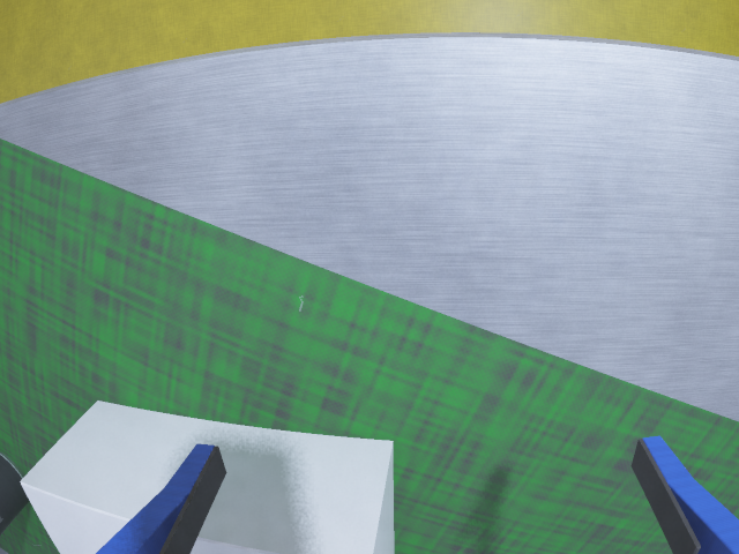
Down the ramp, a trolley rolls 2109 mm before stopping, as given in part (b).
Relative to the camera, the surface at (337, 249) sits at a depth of 186 mm.
